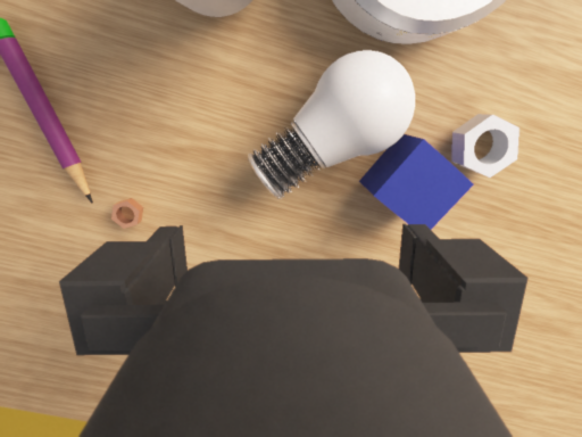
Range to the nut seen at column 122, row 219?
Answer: Around 19.2 cm.
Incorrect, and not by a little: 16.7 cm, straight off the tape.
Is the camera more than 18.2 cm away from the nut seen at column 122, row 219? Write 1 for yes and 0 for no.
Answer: 0
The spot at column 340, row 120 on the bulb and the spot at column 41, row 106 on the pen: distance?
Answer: Around 11.7 cm.
